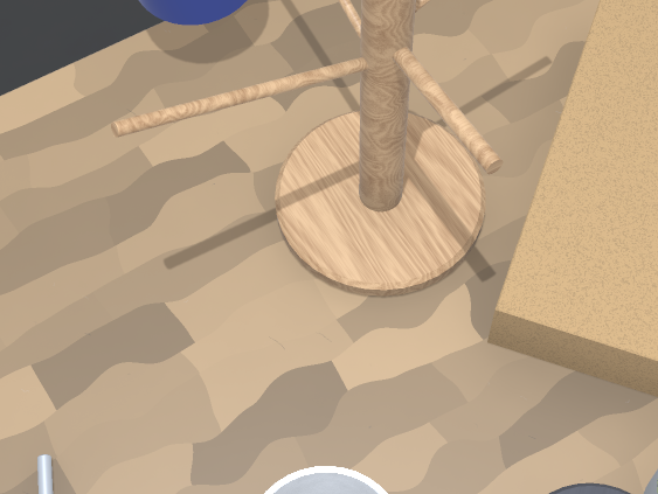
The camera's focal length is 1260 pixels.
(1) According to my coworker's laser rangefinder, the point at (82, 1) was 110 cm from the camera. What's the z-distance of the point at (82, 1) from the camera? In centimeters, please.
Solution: 110 cm
